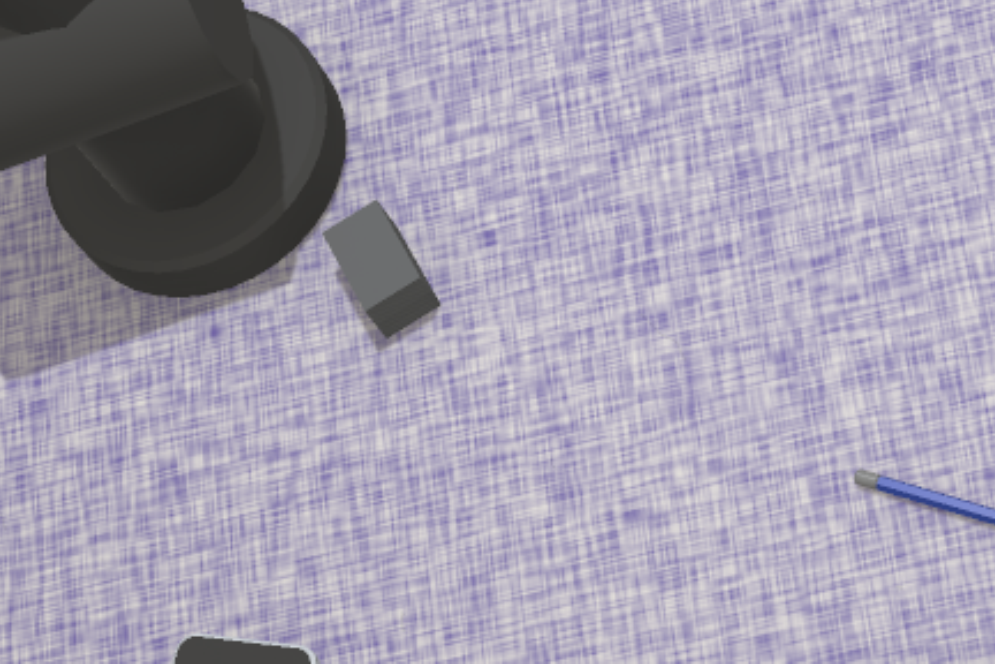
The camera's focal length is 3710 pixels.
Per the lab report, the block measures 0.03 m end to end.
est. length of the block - 0.03 m
